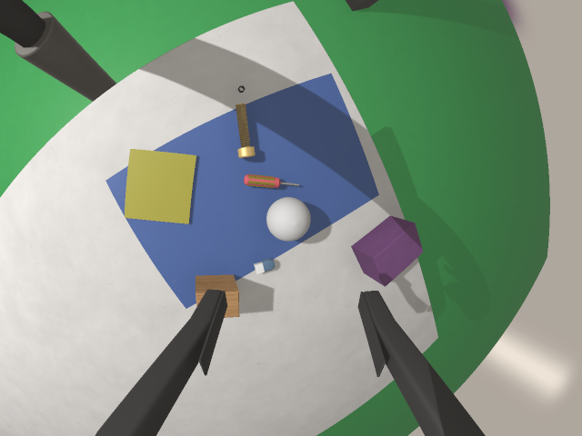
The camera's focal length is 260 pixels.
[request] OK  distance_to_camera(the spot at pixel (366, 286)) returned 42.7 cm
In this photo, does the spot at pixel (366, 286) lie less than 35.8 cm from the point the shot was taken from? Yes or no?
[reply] No.
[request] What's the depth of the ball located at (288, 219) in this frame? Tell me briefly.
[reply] Measured from the camera, the ball located at (288, 219) is 29.6 cm away.
